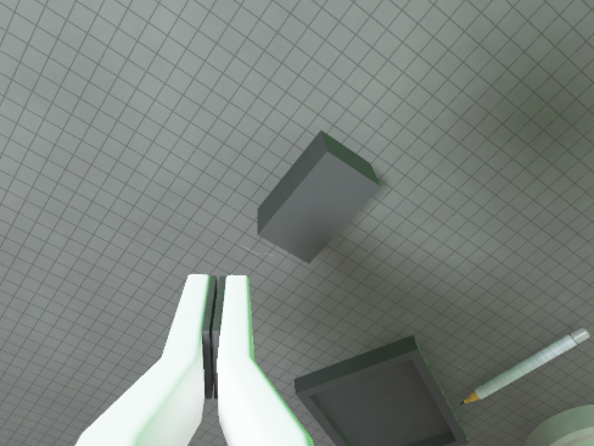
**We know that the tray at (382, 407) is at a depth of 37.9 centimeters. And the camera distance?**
The depth is 37.9 centimeters.

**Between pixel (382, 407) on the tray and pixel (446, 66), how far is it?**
25.4 centimeters

